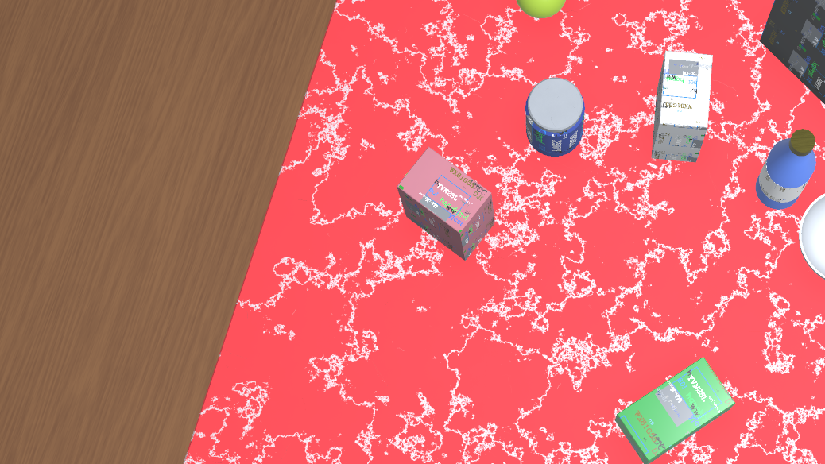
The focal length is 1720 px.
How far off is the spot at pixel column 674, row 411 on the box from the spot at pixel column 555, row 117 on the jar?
0.4 m
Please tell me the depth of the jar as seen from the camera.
2.22 m
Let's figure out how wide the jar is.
0.07 m
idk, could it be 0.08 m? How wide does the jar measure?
0.07 m
